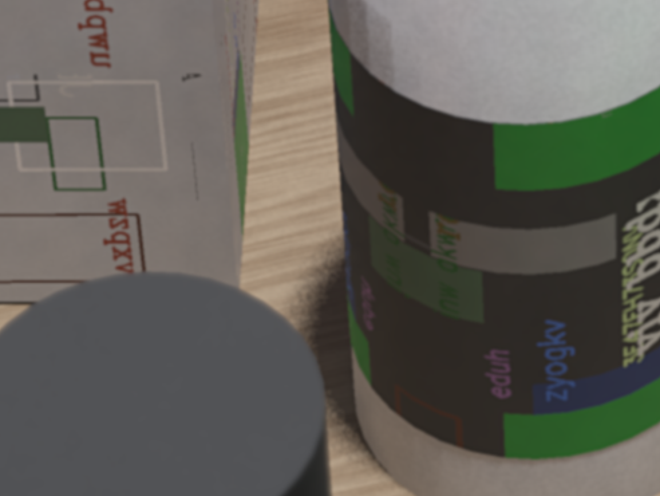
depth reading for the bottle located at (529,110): 65.8 centimeters
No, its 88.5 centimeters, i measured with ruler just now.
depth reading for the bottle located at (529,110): 88.5 centimeters
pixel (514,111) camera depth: 88.5 centimeters
